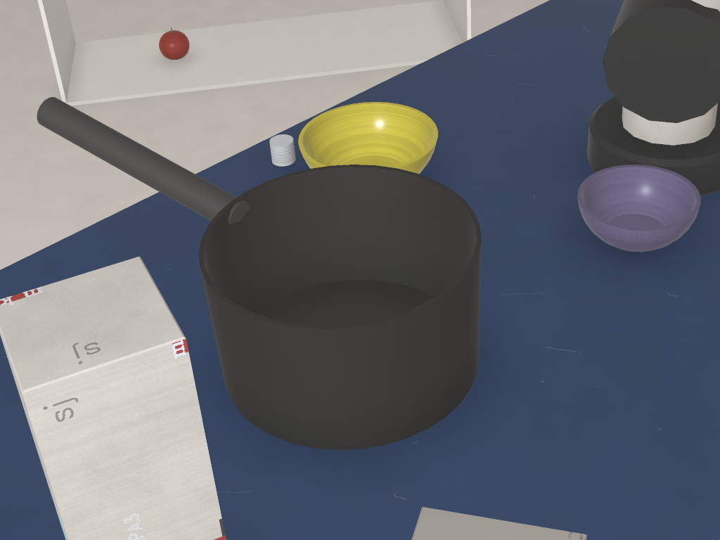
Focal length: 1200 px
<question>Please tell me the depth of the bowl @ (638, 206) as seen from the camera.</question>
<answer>approximately 879 mm</answer>
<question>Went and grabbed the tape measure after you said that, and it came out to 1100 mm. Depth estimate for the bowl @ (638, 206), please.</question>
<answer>1100 mm</answer>
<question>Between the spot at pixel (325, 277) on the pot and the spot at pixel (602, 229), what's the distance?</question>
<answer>approximately 243 mm</answer>
